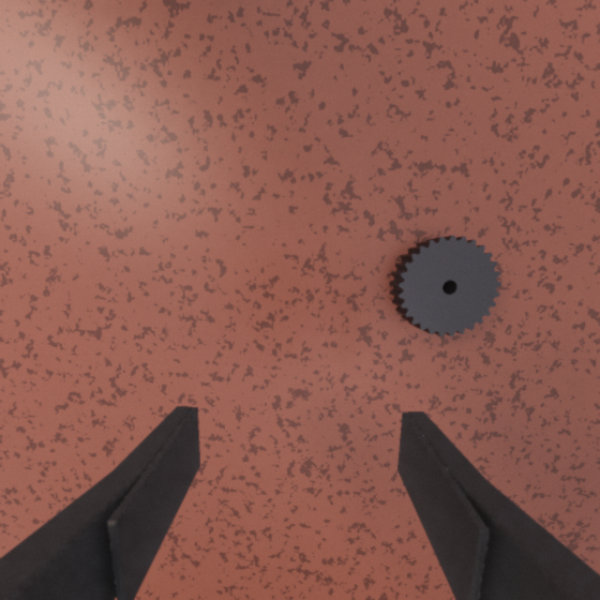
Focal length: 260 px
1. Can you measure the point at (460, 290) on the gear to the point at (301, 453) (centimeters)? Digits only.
12.3
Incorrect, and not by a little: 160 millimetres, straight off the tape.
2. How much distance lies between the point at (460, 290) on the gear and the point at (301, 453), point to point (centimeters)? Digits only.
16
